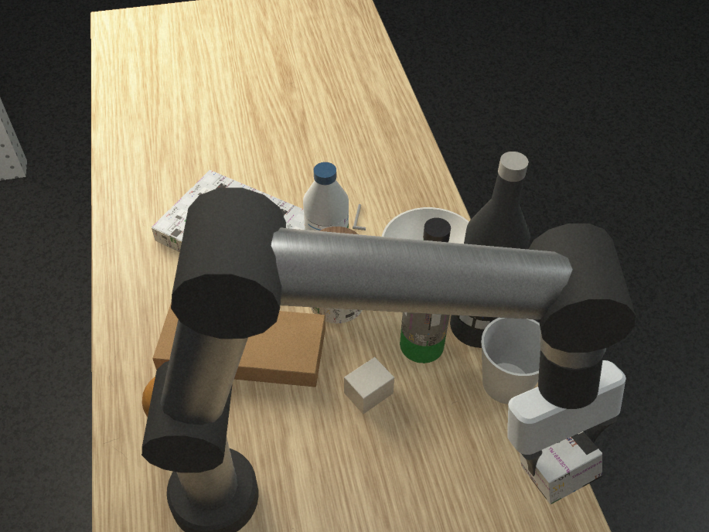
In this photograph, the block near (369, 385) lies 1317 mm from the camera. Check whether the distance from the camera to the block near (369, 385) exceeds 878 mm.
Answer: yes
